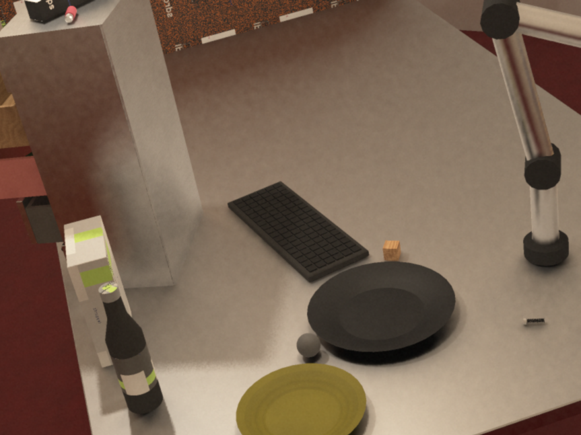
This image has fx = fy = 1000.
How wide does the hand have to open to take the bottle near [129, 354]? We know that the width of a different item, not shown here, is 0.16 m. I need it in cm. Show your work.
Depth: about 155.4 cm
Opposite edges: (109, 353), (145, 341)
Span in pixels = sqrt((145 - 109)^2 + (353 - 341)^2) = 38 px
Physical span = depth * span in pixels / focal length = 155.4 * 38 / 1000 = 5.9 cm
